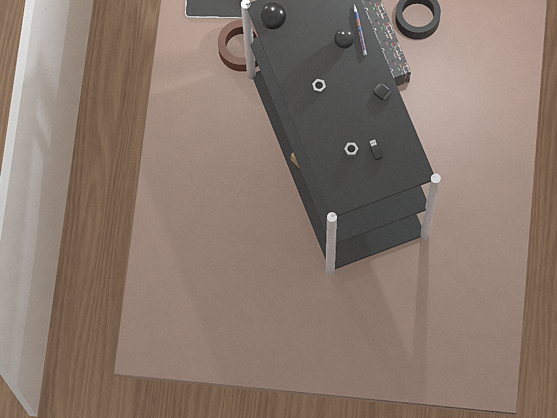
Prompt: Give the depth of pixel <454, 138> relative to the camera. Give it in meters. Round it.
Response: Around 5 metres.

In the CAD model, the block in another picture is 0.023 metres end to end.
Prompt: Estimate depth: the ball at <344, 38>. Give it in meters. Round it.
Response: 4.6 metres, roughly.

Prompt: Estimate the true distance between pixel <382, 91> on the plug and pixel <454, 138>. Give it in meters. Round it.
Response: Close to 0.5 metres.

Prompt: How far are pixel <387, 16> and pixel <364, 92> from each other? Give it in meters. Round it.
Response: I'd say 0.5 metres.

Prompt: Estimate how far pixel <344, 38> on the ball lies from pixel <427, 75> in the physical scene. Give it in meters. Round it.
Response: Just about 0.6 metres.

